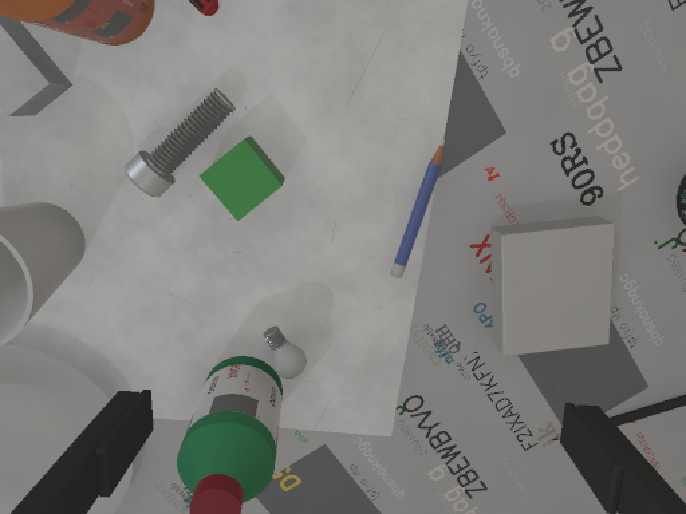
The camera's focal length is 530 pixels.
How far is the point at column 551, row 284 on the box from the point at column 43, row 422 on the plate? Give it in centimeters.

42

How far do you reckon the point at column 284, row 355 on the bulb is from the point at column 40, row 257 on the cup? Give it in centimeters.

18

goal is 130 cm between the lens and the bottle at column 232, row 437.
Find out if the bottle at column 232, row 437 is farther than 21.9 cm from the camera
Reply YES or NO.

YES

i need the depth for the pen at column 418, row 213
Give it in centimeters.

39.7

